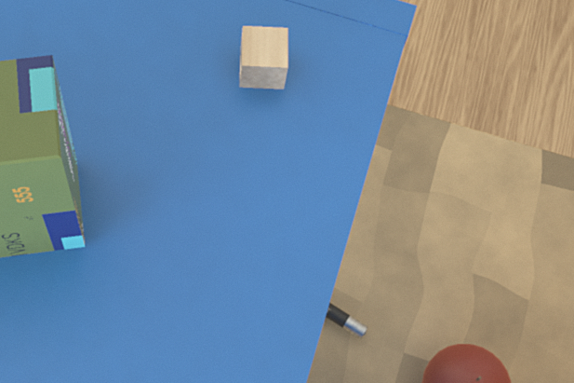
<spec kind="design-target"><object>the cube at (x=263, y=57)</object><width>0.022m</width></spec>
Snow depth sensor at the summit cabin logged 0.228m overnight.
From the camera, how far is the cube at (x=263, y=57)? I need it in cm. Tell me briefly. I'd say 41.1 cm.
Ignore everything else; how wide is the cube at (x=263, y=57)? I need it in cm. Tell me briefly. The cube at (x=263, y=57): about 1.9 cm.
